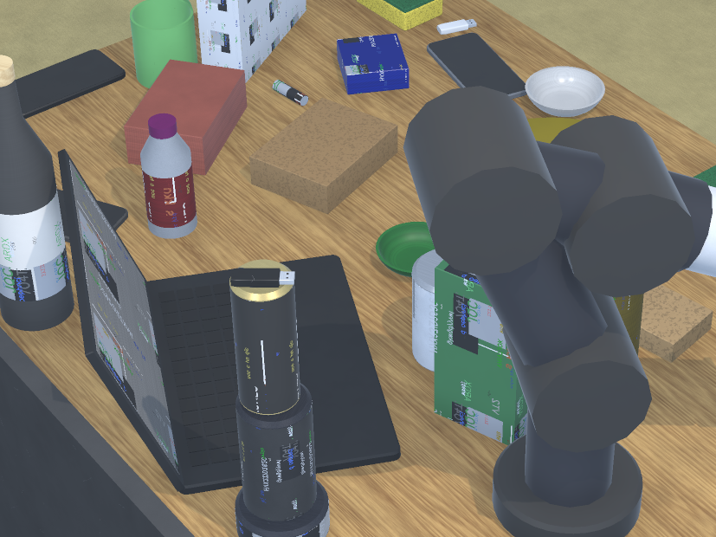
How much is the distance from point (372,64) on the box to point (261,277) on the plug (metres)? Approximately 0.8 m.
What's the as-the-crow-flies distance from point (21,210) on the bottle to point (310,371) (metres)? Close to 0.33 m.
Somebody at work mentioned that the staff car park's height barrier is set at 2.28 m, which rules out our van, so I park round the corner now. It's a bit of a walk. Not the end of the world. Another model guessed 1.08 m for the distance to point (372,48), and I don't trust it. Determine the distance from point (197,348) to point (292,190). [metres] Around 0.28 m.
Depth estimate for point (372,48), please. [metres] Roughly 2.29 m.
